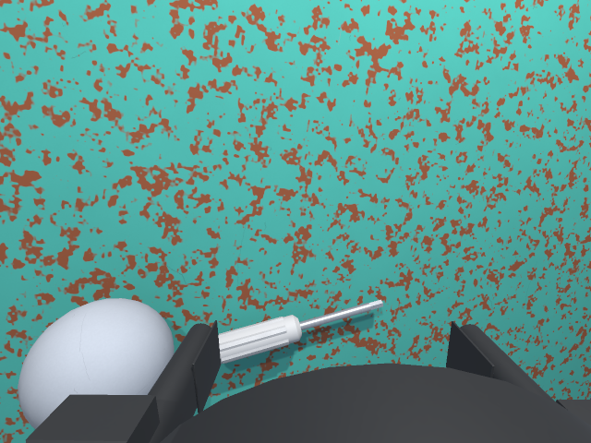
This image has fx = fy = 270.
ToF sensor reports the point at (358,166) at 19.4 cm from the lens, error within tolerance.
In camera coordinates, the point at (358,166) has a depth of 19.4 cm.
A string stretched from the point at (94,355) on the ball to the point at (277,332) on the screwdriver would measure 9.9 cm.
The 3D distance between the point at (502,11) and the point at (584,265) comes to 22.9 cm.
